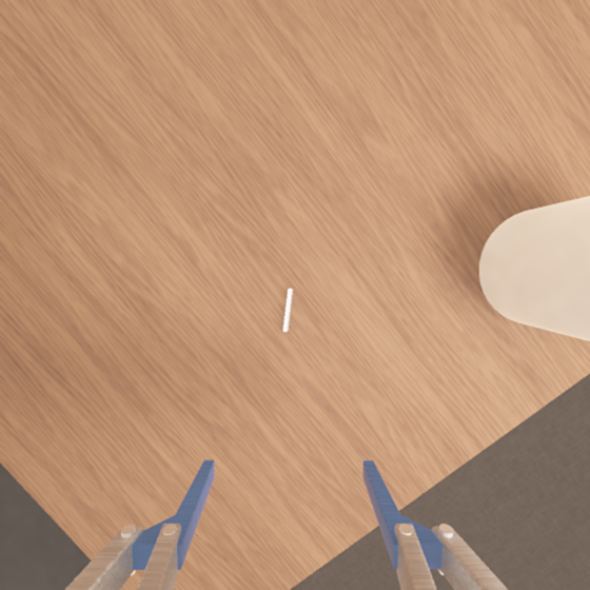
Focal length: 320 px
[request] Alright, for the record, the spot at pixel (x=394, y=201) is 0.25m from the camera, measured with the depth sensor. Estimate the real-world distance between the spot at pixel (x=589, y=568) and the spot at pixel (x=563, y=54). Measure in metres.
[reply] 1.726
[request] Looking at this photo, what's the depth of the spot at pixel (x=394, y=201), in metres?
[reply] 0.25
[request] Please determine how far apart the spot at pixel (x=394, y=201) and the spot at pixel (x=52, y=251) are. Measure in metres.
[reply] 0.273
